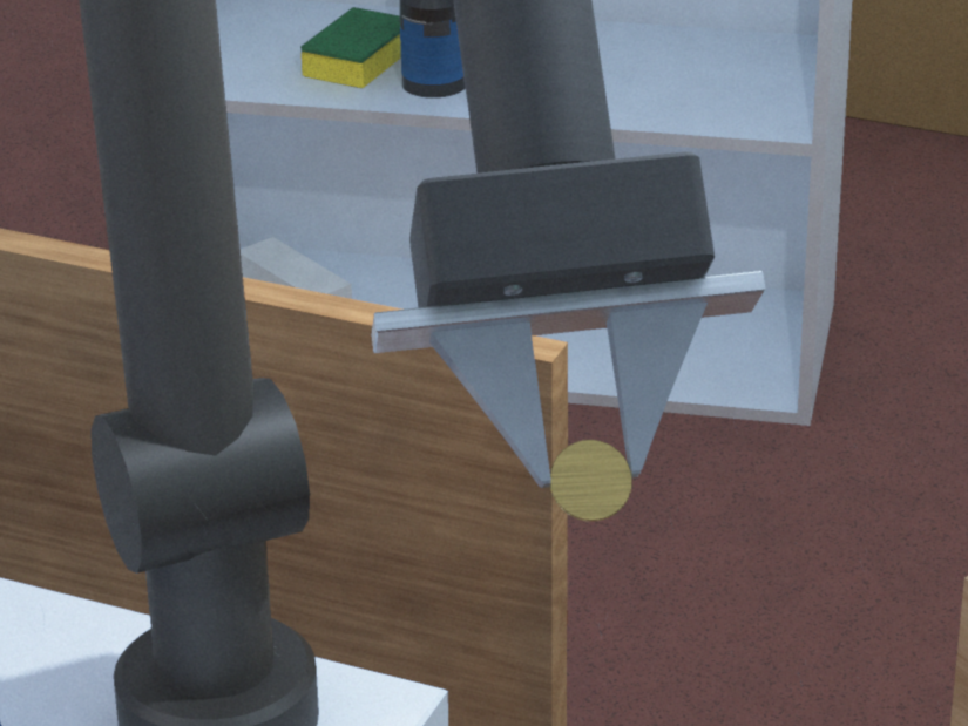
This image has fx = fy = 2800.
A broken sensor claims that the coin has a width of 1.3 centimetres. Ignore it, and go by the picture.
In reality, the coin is 2.2 centimetres wide.
